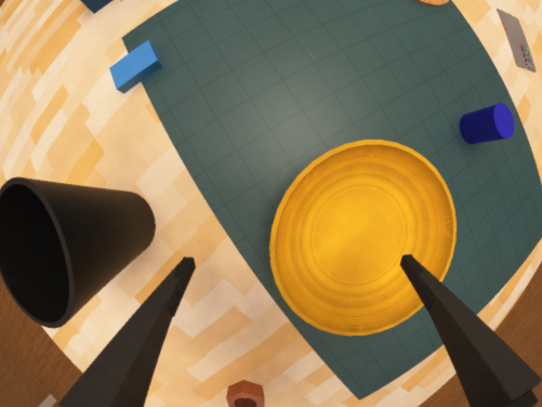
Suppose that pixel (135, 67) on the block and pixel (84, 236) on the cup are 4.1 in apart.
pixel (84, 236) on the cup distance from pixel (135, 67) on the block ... 4.1 in
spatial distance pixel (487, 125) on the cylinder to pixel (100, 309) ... 10.9 in
